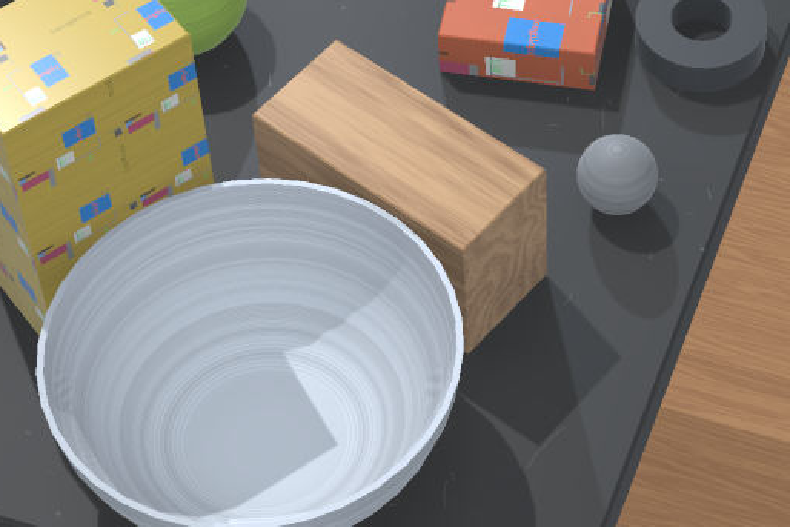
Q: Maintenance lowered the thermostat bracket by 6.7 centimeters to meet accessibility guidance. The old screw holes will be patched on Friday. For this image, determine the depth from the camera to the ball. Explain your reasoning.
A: True size ~ 3.8 cm
Edges: (578, 174), (657, 174)
Size in the image = 657 - 578 = 79 px
Focal length ~ 2740 px
Distance from the camera = focal length * true size / size in the image = 2740 * 3.8 / 79 = 131.8 cm
